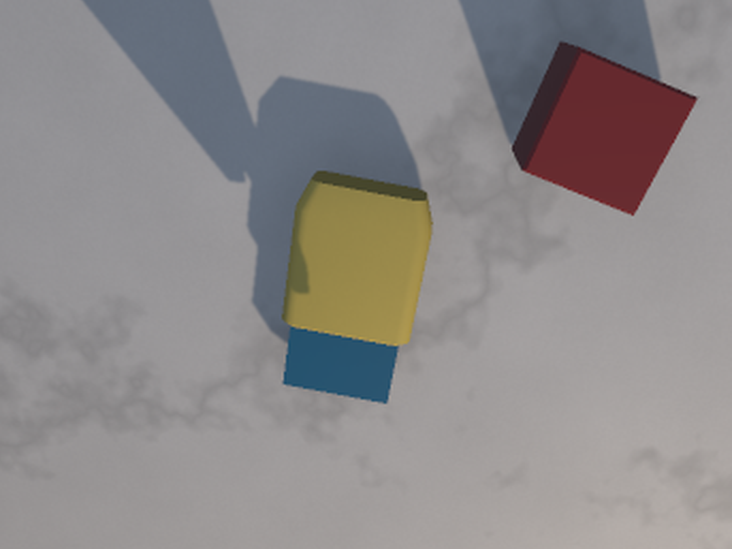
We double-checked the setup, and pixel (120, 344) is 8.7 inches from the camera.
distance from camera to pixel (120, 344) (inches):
8.7
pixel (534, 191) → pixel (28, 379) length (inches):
6.5
